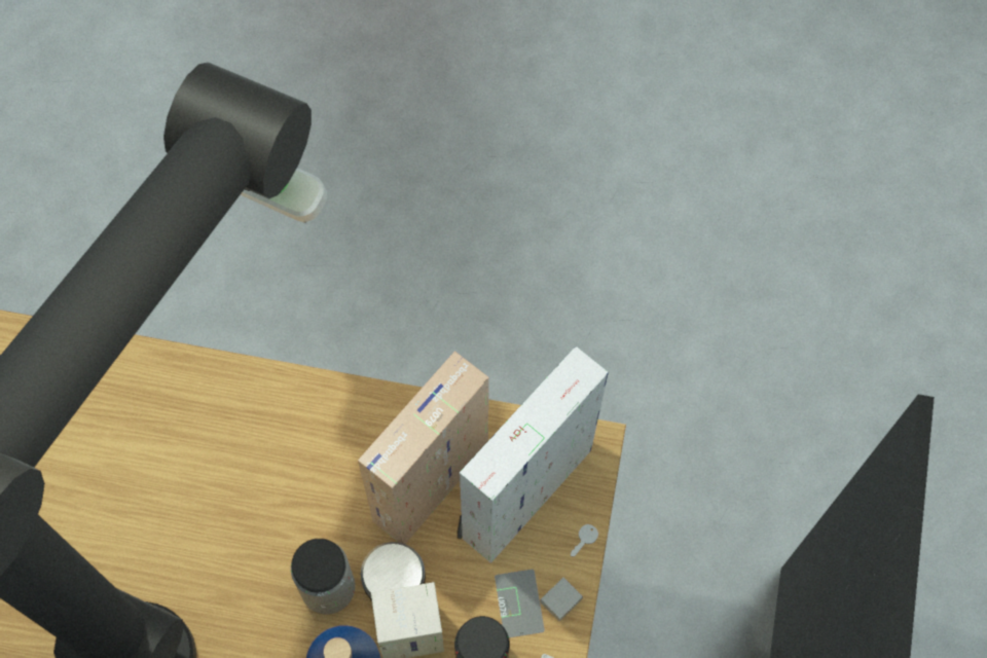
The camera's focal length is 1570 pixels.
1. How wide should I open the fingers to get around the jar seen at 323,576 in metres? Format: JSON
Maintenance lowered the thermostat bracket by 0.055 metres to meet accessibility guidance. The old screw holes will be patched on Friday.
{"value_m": 0.07}
